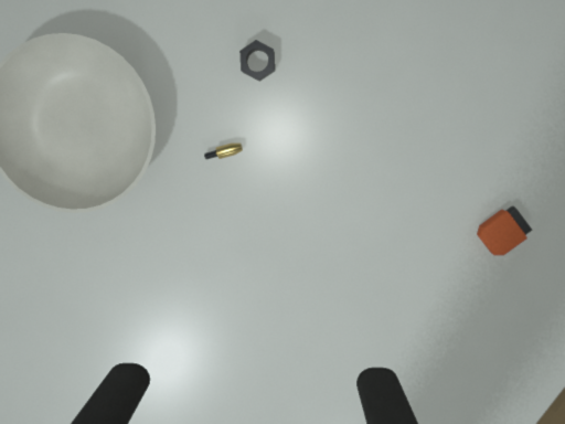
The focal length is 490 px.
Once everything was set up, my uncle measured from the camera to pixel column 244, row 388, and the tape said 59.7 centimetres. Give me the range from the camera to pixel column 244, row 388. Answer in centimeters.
59.7 centimetres
